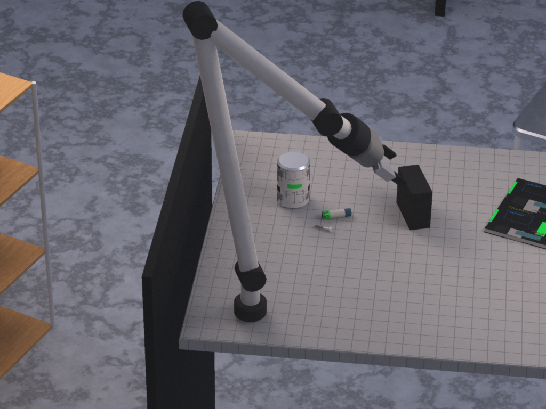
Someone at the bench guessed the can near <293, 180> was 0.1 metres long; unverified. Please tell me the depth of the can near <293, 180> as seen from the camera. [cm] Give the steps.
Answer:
True span ≈ 12.7 cm
Opposite edges: (293, 152), (293, 208)
Apparent span = 208 - 152 = 56 px
Focal length ≈ 1840 px
Distance from the camera = focal length × true span / apparent span = 1840 × 12.7 / 56 = 417.3 cm
